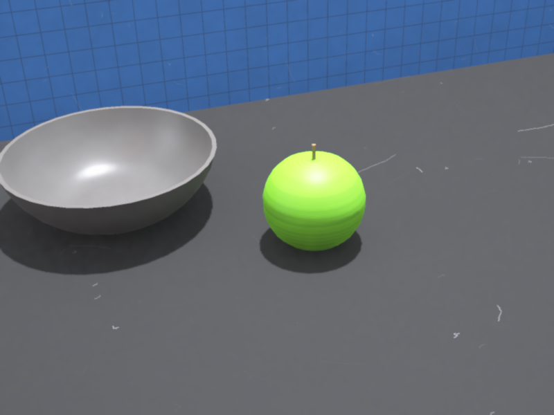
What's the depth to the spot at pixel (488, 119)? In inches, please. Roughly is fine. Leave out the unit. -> 27
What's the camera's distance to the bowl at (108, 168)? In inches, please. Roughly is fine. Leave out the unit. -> 24
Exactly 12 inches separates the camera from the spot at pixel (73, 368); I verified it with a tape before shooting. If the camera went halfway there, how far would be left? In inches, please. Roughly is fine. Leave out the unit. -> 6
